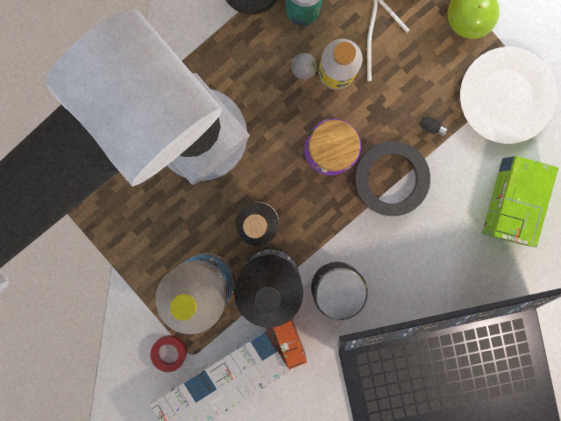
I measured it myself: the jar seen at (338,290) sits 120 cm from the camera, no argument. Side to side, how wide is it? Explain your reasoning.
Distance from the camera: about 120.0 cm, as given
Opposite edges: (317, 270), (359, 311)
Size in pixels = sqrt((359 - 317)^2 + (311 - 270)^2) = 59 px
Focal length: about 820 px
True size = distance from the camera * size in pixels / focal length = 120.0 * 59 / 820 = 8.6 cm
